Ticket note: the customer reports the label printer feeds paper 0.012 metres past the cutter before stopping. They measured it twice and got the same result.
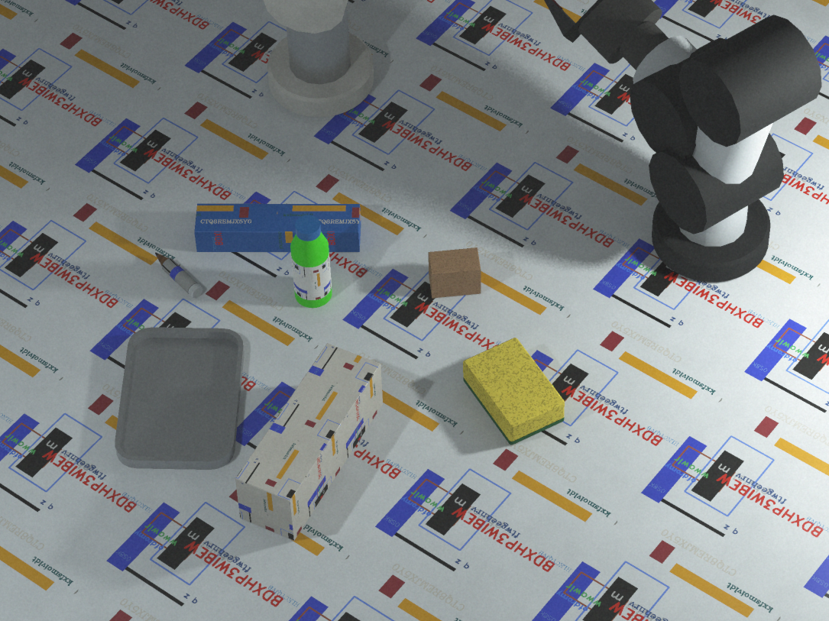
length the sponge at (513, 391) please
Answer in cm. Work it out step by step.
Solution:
Depth ≈ 320.7 cm
Endpoints: (485, 351), (542, 430)
Span in pixels = √((542 − 485)² + (430 − 351)²) = 97 px
Focal length ≈ 2740 px
Actual span = depth × span in pixels / focal length = 320.7 × 97 / 2740 = 11.4 cm
